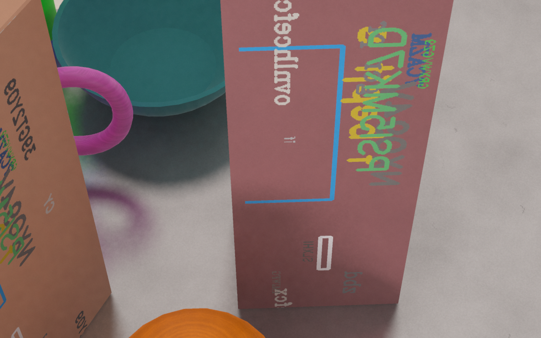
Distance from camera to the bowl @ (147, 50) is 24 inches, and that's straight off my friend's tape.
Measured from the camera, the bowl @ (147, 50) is 24 inches away.
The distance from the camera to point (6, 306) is 16.8 inches.
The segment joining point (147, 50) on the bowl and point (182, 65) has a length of 0.9 inches.
